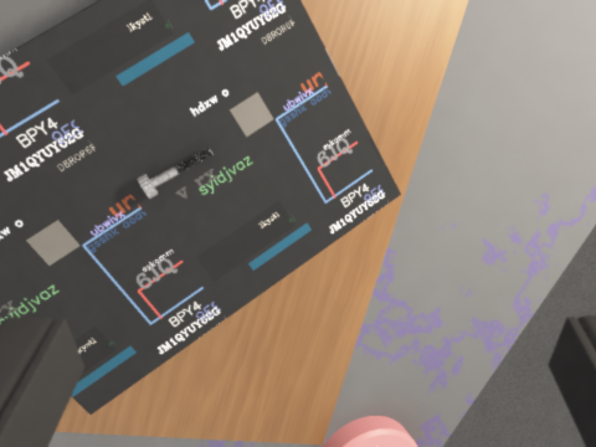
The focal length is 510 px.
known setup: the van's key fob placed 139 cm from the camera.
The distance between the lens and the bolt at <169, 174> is 25.9 cm.
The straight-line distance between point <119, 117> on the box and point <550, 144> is 32.8 cm.
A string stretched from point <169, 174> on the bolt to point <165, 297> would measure 7 cm.
